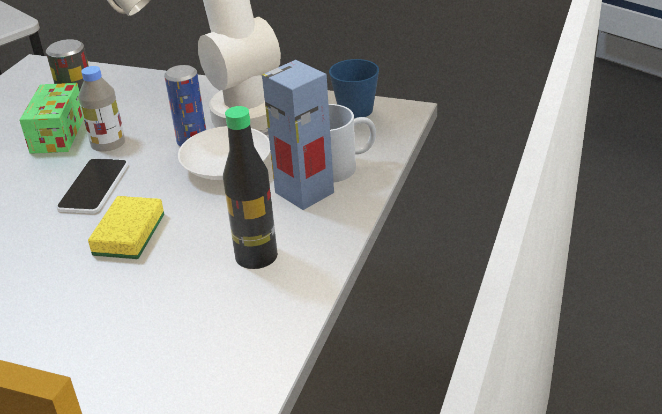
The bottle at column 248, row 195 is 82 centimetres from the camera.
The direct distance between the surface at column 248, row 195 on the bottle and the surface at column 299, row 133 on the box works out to 11 centimetres.
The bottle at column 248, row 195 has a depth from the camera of 82 centimetres.
